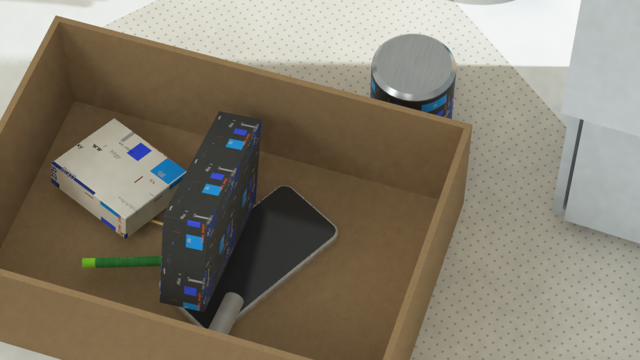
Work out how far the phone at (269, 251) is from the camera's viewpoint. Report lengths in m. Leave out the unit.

1.6

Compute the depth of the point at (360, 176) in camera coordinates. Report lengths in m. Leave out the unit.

1.65

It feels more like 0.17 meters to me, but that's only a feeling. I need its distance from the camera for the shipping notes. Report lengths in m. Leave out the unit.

1.65

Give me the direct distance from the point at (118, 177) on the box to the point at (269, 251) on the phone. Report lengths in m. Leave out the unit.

0.15

